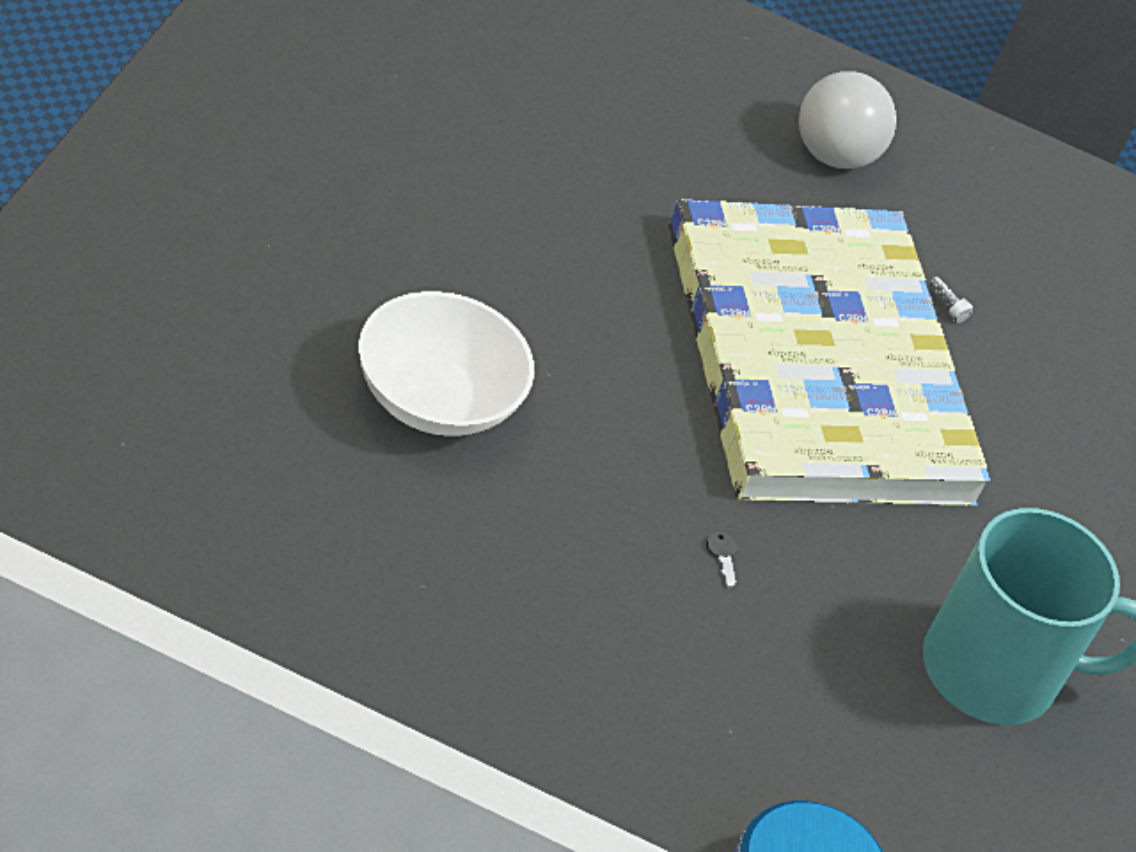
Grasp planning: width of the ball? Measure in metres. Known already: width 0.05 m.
0.05 m

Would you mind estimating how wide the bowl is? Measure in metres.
0.08 m wide.

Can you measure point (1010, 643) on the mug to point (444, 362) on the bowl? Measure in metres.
Straight line: 0.3 m.

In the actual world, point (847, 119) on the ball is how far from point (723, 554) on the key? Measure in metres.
I get 0.28 m.

